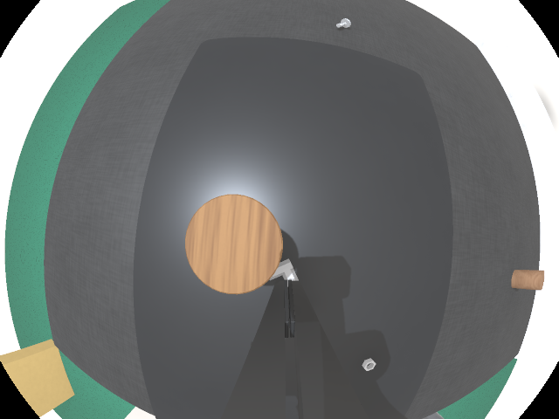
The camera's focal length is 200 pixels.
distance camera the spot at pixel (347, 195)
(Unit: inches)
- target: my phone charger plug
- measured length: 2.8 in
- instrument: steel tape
5.5
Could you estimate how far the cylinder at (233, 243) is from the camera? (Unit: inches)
2.8
